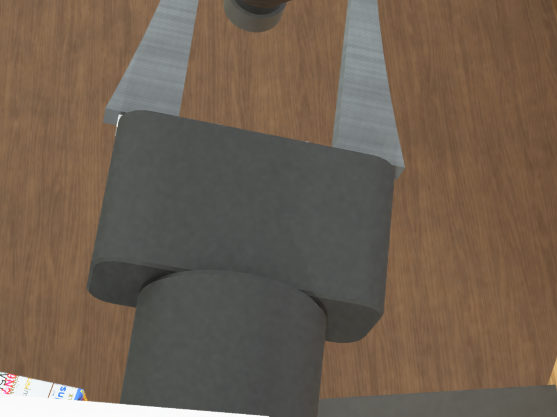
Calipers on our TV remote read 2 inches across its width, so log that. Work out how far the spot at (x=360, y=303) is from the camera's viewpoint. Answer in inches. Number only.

17.4

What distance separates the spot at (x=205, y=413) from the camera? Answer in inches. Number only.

10.8

